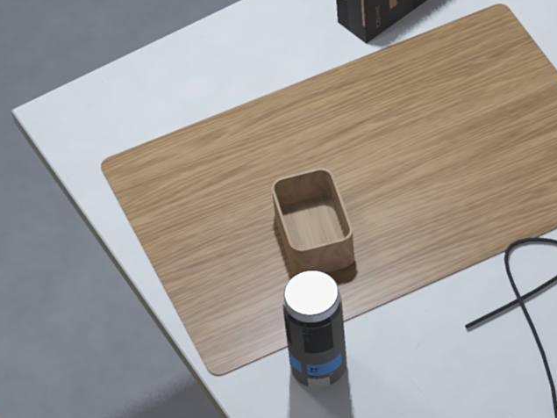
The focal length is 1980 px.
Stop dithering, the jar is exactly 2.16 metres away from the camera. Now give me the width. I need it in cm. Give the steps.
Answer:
Distance from the camera = 216.0 cm (as stated)
Edge pixels: (286, 332), (343, 326)
Size in the image = √((343 - 286)² + (332 - 326)²) = 57 px
True size = distance from the camera · size in the image / focal length = 216.0 · 57 / 1980 = 6.2 cm
